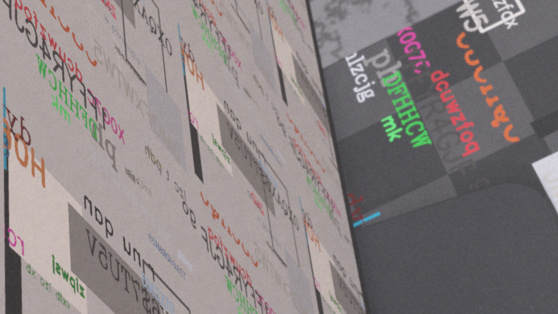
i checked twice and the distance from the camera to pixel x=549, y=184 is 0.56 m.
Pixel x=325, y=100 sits 0.537 m from the camera.
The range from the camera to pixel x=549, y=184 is 0.56 m.
